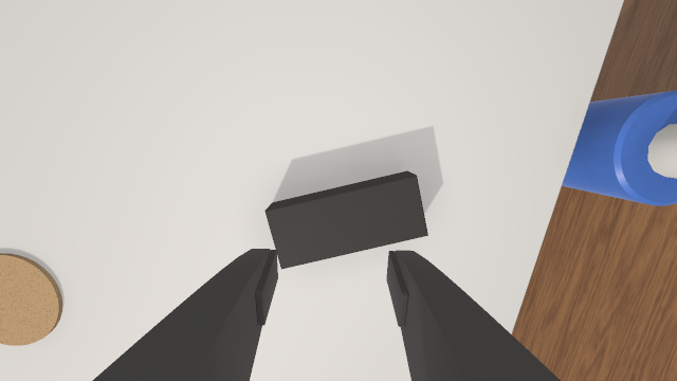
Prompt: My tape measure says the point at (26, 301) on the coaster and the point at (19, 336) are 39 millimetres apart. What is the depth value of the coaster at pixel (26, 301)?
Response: 296 millimetres

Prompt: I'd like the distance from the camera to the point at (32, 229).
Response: 289 millimetres

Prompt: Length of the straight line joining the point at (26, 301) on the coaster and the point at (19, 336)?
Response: 39 millimetres

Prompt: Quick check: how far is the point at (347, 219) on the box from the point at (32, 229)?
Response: 295 millimetres

